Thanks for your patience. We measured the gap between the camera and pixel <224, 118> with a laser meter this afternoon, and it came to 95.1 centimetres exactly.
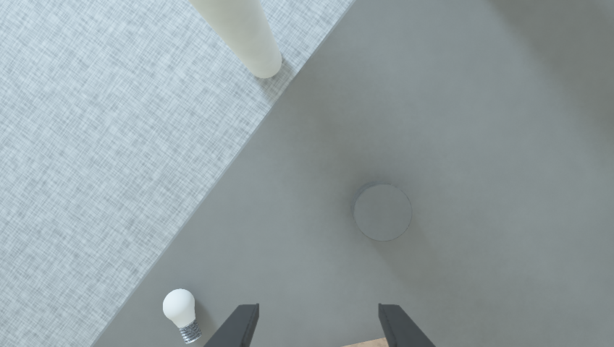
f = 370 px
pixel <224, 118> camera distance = 95.1 centimetres
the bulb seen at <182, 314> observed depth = 23.8 centimetres
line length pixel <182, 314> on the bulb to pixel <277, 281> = 6.4 centimetres
